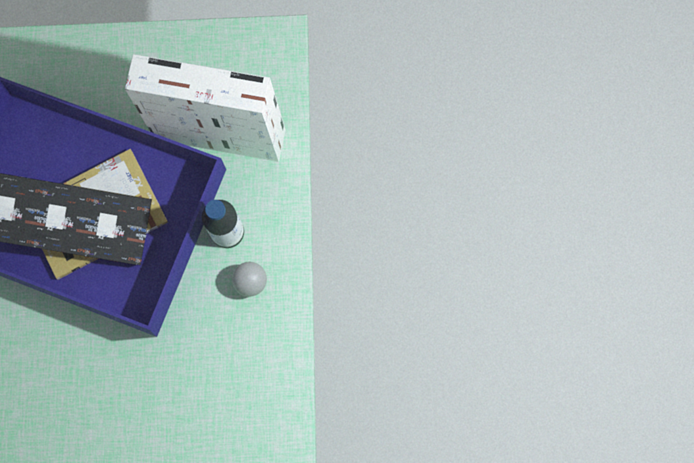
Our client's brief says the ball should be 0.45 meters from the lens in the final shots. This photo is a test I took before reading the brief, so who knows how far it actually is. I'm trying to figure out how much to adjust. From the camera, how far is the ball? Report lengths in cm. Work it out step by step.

True size ≈ 5.5 cm
Edges: (237, 266), (261, 291)
Size in the image = sqrt((261 - 237)^2 + (291 - 266)^2) = 35 px
Focal length ≈ 1650 px
Distance = focal length * true size / size in the image = 1650 * 5.5 / 35 = 259.3 cm
